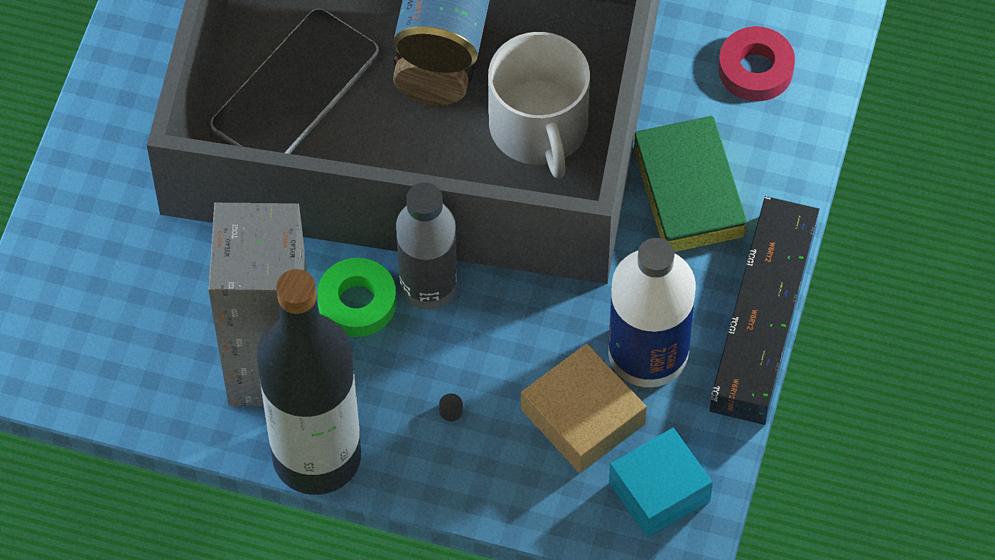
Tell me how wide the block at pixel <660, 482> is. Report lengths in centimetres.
7 centimeters.
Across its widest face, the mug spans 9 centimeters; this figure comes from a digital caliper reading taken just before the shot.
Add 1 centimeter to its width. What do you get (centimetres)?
10 centimeters.
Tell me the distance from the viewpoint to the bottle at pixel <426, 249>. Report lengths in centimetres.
287 centimeters.
